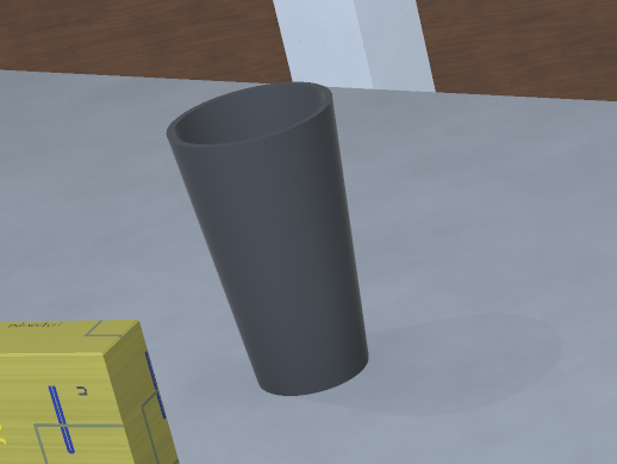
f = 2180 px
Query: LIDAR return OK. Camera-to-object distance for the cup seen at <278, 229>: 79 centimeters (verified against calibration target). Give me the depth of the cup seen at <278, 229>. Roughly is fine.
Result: 79 centimeters
